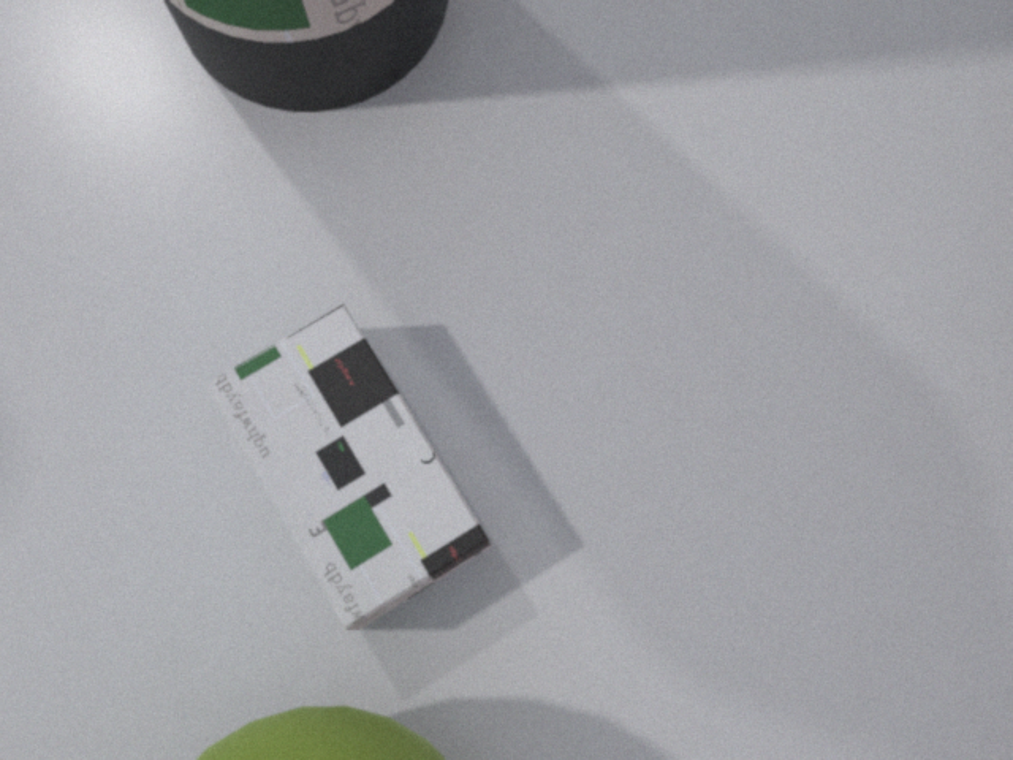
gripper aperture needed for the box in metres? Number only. 0.042
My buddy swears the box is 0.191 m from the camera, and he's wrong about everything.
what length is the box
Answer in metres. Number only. 0.076
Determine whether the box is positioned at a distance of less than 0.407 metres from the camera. Yep.
